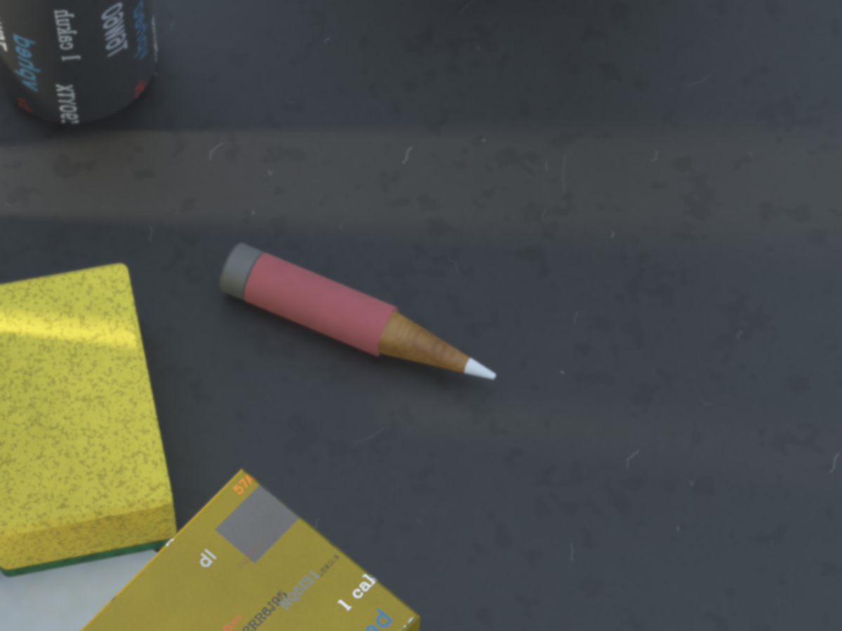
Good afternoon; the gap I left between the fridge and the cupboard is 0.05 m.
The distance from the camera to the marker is 0.93 m.
